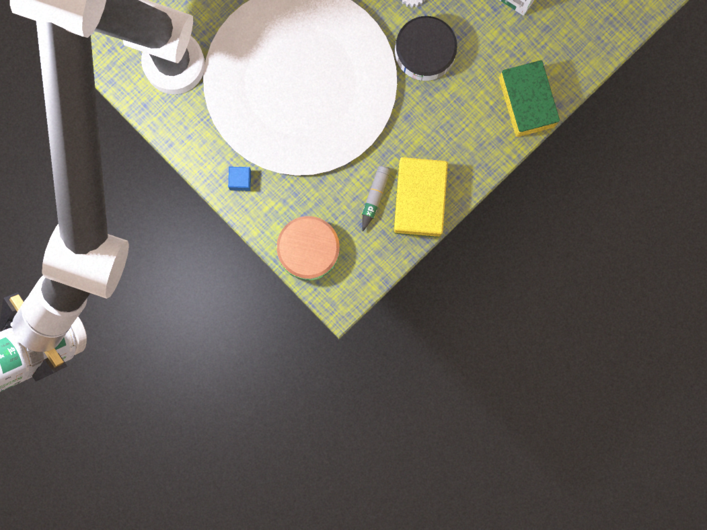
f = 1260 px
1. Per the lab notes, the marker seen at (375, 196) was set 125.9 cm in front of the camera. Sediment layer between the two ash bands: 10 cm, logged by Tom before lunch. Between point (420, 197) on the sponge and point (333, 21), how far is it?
About 20.5 cm
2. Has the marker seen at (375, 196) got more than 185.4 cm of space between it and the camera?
No
